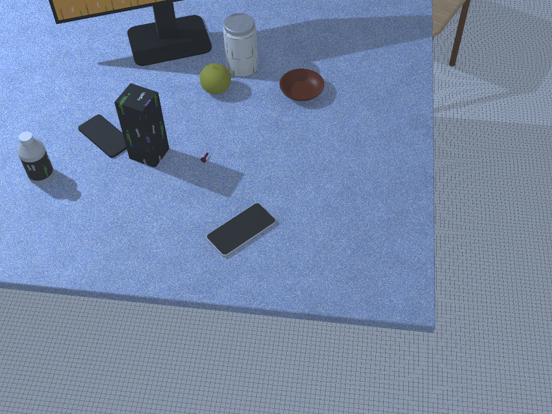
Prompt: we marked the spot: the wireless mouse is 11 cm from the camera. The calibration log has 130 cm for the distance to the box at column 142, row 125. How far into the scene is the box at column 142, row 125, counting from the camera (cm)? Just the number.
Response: 130

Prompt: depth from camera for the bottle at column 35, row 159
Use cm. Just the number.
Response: 132

